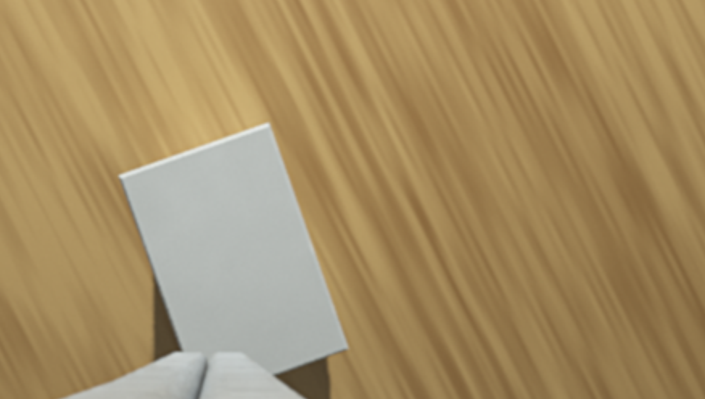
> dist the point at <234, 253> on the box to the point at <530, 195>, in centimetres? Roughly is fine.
It's about 13 centimeters.
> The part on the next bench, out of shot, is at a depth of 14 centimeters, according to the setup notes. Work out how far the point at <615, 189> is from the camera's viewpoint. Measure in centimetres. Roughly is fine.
About 26 centimeters from the camera.
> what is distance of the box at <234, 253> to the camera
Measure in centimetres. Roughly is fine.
The depth is 17 centimeters.
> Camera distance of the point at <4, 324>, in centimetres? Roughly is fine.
Somewhere near 22 centimeters.
